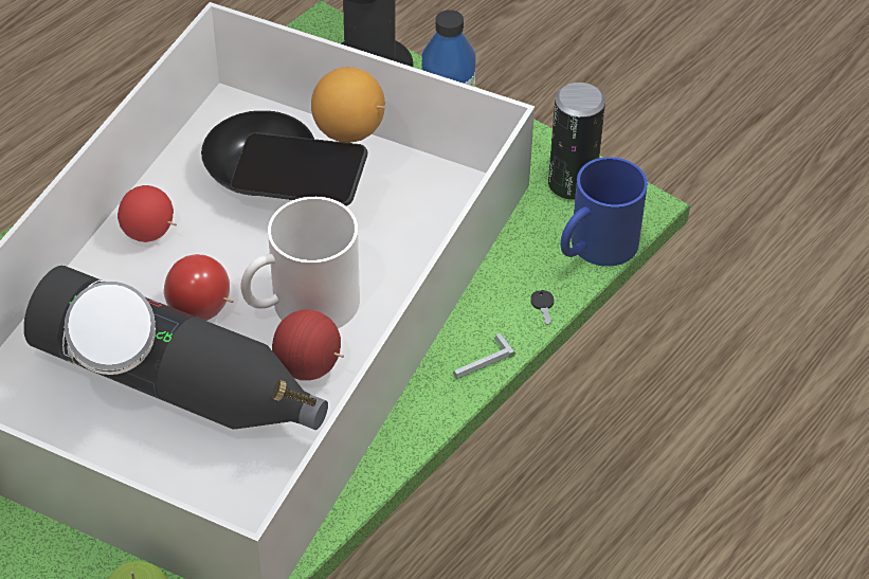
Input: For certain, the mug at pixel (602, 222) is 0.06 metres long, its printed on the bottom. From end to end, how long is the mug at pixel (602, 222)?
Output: 0.06 metres.
